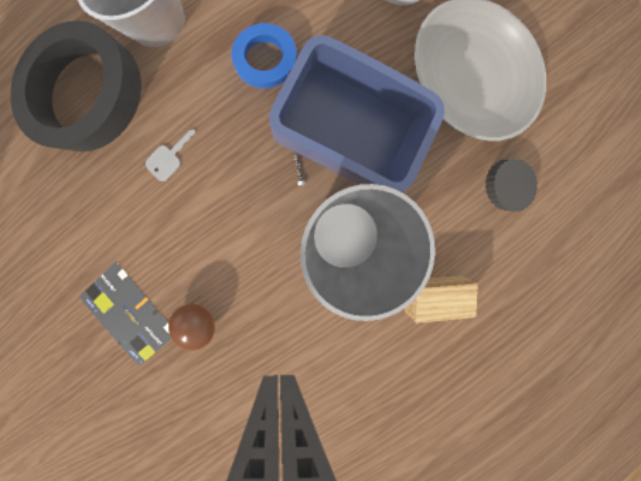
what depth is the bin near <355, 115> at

The camera is 13.8 in from the bin near <355, 115>.

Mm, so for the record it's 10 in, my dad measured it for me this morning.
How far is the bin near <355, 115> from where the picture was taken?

The answer is 10 in.

